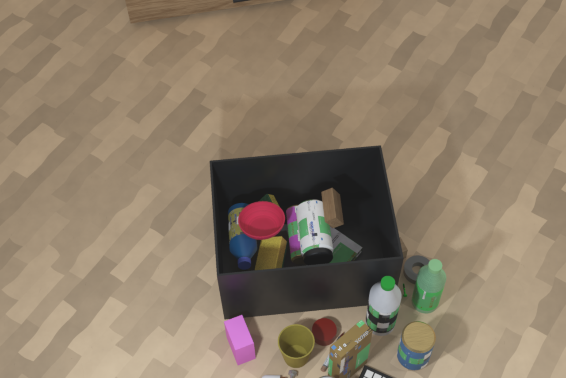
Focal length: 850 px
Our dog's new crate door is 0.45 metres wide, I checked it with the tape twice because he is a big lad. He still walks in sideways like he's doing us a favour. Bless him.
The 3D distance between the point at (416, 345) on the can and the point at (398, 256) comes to 0.19 metres.
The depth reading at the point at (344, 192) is 2.12 metres.
